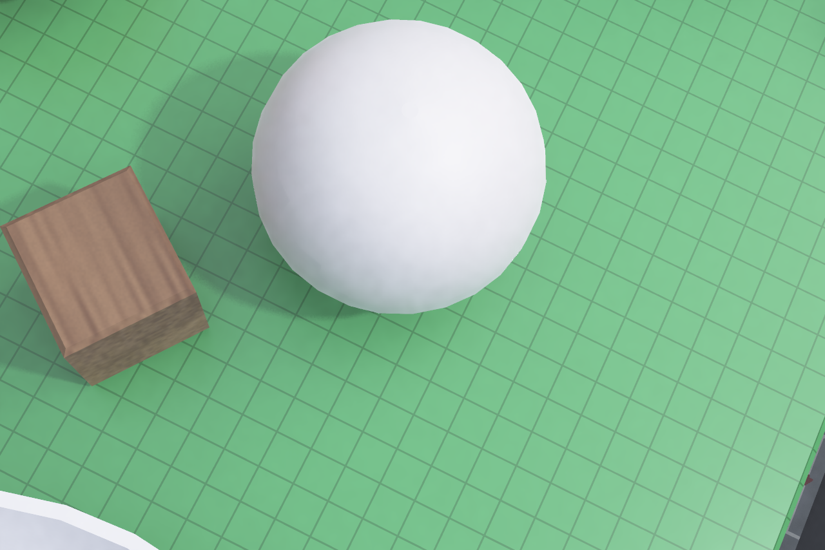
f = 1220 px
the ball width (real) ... 2.5 in
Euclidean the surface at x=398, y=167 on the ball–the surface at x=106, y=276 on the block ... 2.7 in
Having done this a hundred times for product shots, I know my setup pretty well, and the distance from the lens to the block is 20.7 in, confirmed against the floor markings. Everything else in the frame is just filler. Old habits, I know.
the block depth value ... 20.7 in
